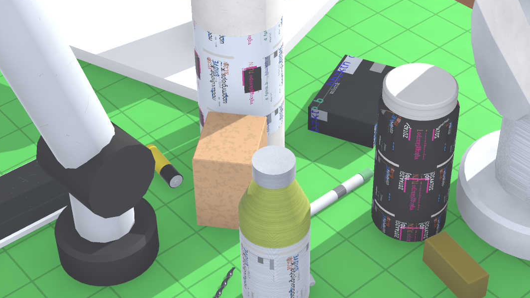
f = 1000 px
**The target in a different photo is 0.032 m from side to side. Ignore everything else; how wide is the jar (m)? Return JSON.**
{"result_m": 0.06}

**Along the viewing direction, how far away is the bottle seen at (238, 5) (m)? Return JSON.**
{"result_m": 0.774}

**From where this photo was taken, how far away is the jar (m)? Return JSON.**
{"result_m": 0.745}

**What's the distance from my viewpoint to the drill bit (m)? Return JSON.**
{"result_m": 0.778}

